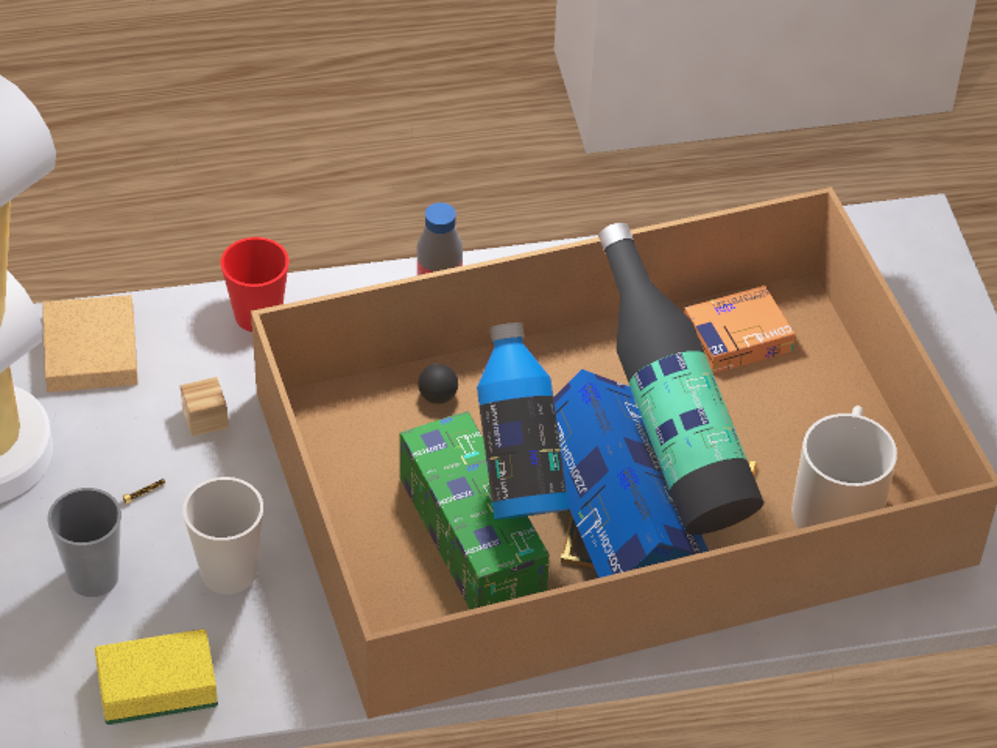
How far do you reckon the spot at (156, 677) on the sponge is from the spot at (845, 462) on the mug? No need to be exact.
About 0.7 meters.

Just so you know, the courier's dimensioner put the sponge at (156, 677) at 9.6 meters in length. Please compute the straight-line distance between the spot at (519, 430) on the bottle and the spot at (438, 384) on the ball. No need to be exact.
About 0.2 meters.

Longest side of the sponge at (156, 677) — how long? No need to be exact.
Roughly 0.1 meters. The 9.6 meters figure must have the wrong number or unit.

